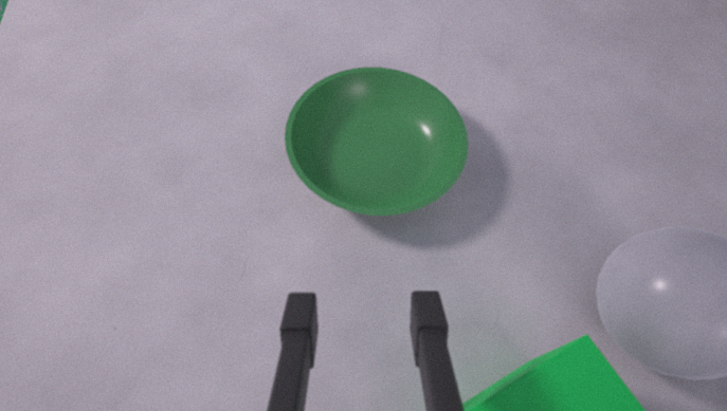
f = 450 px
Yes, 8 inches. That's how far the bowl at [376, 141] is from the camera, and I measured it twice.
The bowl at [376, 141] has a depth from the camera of 8 inches.
